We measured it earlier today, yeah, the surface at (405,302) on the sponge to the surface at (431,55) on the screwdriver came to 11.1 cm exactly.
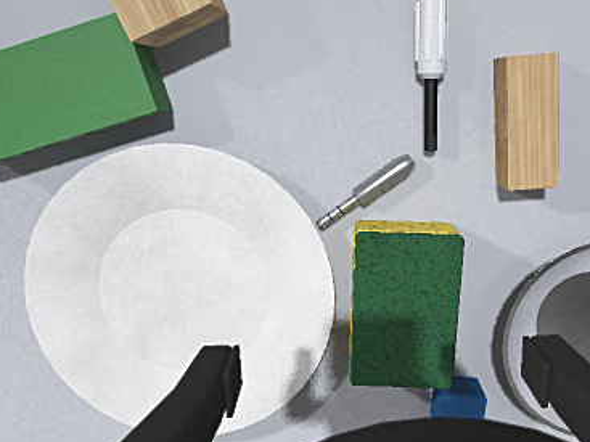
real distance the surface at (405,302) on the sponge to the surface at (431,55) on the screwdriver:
11.1 cm
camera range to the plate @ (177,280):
29.6 cm
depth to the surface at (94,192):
28.2 cm
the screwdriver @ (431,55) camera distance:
25.2 cm
